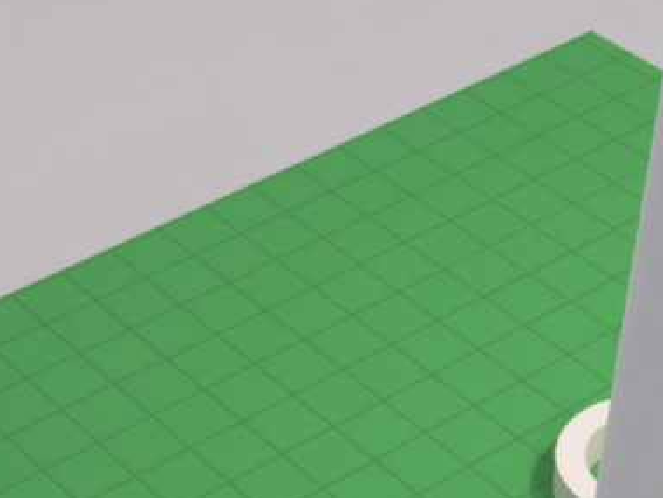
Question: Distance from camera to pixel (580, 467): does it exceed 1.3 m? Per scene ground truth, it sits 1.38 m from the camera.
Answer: yes

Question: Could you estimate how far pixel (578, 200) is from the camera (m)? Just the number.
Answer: 1.65

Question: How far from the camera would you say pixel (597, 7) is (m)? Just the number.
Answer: 3.83

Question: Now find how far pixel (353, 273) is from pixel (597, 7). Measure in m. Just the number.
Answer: 2.32

